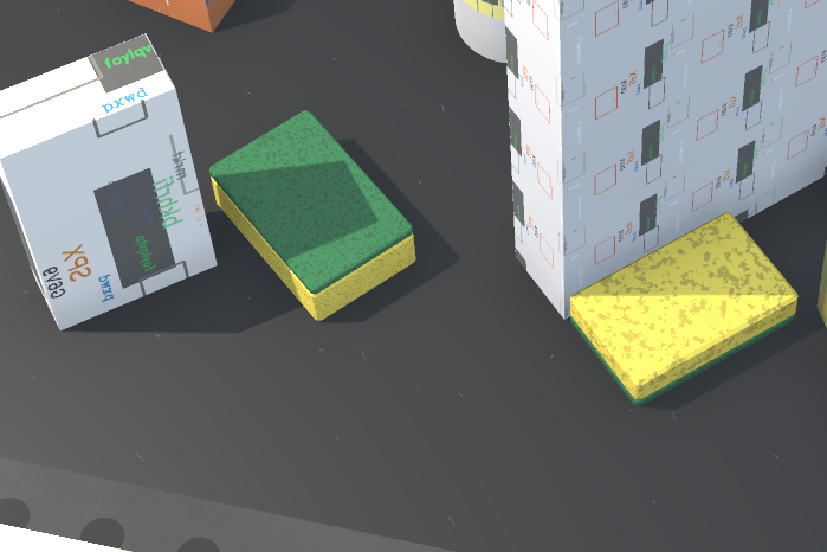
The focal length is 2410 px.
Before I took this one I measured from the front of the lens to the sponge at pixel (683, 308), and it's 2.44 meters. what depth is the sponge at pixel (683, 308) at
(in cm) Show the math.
Depth ~ 244.0 cm, as given
No estimate is needed, so the answer is 244.0 cm.
